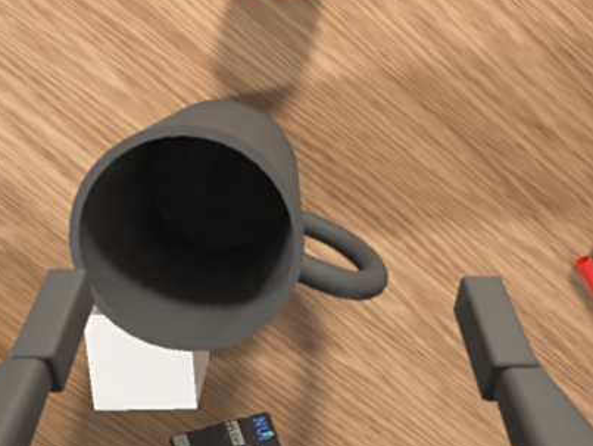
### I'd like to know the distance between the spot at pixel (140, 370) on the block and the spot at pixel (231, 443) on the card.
0.084 m

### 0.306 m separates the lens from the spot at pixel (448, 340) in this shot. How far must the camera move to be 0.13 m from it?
0.176 m

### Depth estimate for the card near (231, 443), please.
0.319 m

